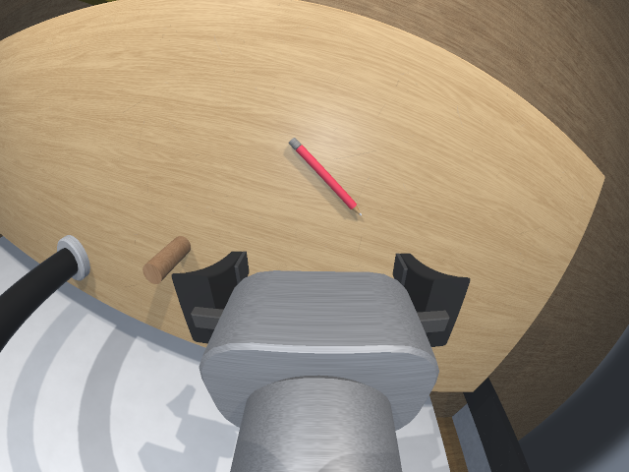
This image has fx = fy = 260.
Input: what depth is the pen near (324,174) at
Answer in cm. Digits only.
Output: 28.2
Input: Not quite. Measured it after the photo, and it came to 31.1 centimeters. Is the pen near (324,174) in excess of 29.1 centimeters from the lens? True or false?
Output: true
